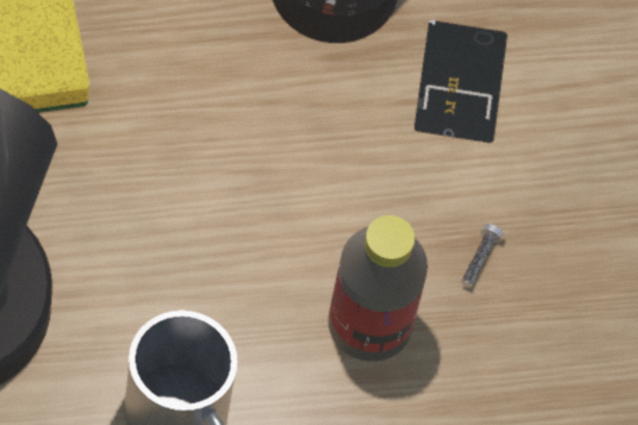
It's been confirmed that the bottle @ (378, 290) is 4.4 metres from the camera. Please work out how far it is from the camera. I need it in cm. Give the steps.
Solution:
Distance from the camera = 440.0 cm (from the question)
So the depth is 440.0 cm.
